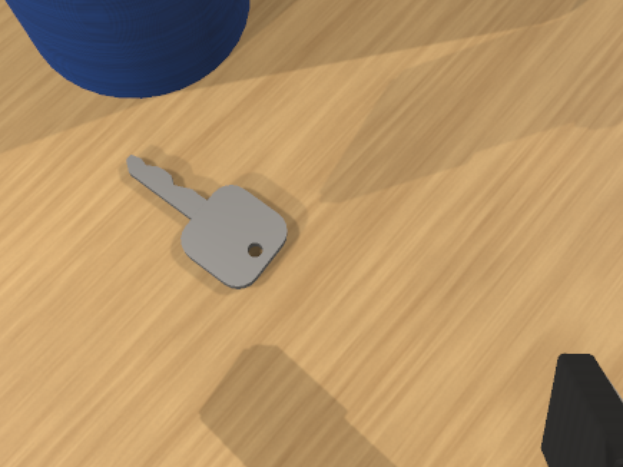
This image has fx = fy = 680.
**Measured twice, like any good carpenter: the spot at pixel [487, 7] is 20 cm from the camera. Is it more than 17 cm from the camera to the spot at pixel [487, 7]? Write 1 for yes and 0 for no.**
1

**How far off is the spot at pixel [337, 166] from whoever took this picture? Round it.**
roughly 18 cm

